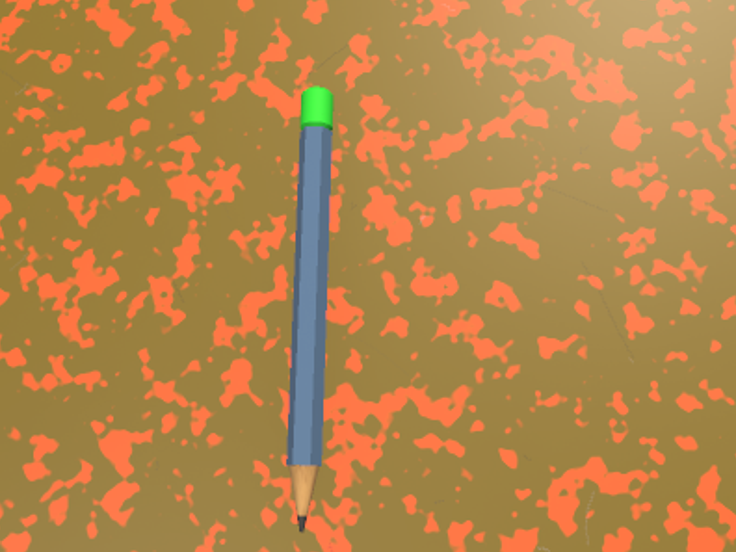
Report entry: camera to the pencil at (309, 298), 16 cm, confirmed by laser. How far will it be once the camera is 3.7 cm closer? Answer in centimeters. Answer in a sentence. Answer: That would be 12.3 cm.
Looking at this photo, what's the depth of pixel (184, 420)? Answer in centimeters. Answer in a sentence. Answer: It's 16.2 cm away.
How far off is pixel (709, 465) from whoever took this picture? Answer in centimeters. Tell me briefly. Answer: Depth: 15.2 cm.
